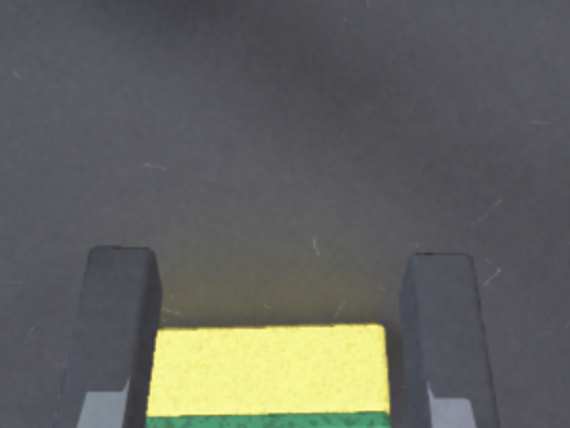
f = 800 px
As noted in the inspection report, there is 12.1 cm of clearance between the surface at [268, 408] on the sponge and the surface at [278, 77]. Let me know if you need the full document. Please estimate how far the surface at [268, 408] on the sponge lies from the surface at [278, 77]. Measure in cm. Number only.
12.1
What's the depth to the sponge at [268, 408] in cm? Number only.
25
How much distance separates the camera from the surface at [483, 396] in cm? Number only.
9.5
